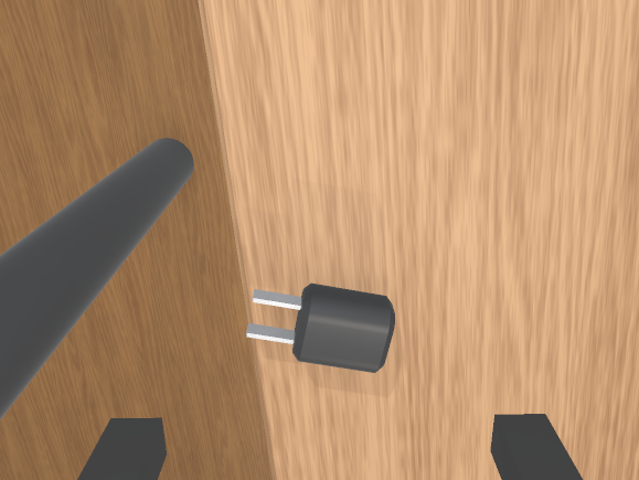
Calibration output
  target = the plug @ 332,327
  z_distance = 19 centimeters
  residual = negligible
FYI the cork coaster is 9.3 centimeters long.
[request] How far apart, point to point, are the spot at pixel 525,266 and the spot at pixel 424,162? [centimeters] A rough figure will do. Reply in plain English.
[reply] Straight line: 6 centimeters.
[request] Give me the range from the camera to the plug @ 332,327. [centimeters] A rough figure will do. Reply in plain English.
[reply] It's 19 centimeters away.
